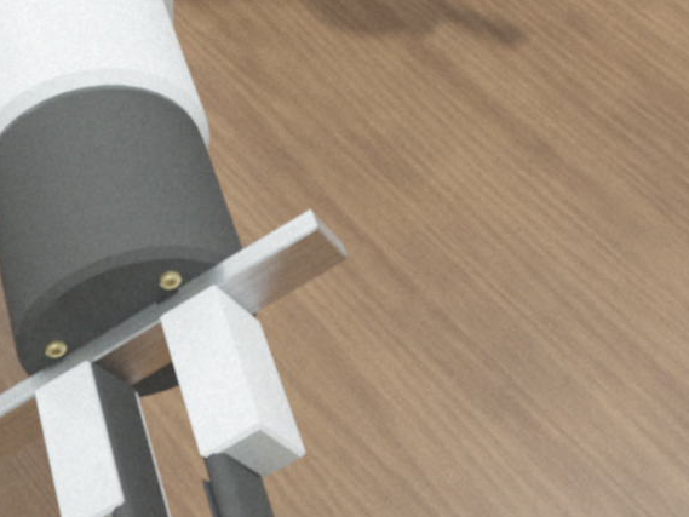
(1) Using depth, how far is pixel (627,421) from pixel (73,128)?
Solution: 304 mm
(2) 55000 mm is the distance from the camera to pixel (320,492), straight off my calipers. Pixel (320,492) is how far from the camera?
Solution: It looks closer to 529 mm, so I'd double-check that 55000 mm.
